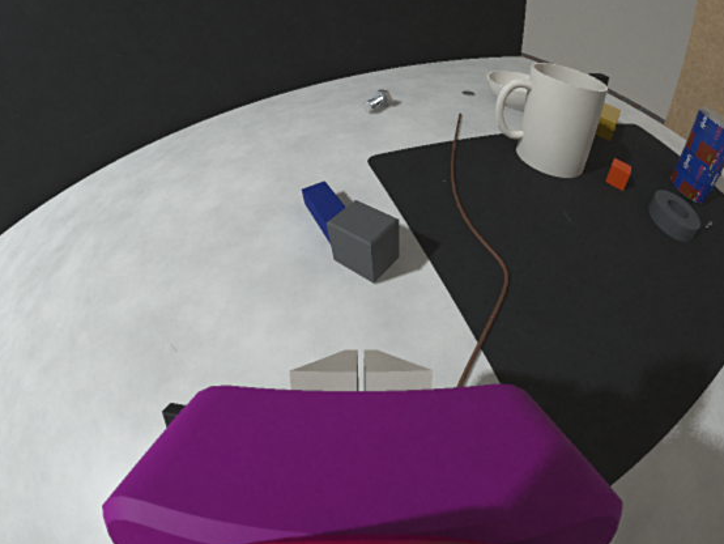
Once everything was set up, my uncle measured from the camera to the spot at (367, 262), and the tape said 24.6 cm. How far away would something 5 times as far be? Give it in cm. It works out to 123 cm.
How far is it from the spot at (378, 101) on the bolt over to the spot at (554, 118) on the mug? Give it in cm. I get 27.6 cm.
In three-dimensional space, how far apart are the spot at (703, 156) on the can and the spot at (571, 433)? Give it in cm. Straight line: 42.4 cm.
